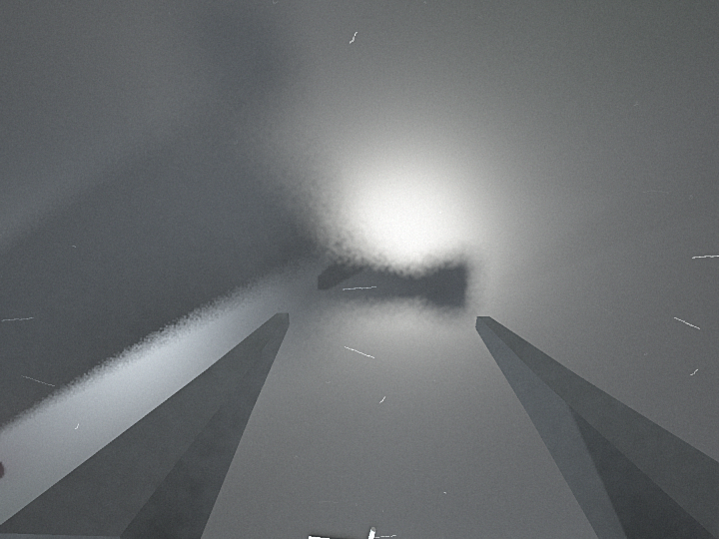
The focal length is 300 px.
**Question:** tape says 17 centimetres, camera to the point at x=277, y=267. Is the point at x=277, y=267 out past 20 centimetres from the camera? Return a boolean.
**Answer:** false

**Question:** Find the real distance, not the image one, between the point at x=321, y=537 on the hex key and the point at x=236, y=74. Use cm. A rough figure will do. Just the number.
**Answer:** 31

